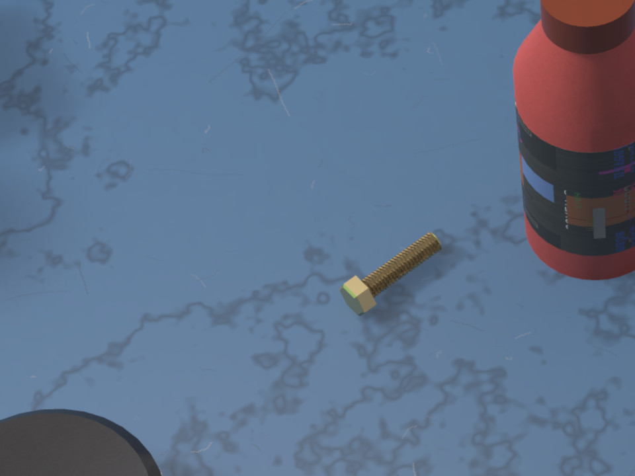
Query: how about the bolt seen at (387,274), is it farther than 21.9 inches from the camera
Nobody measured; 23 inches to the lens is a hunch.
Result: yep
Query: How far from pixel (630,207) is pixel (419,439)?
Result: around 4.2 inches
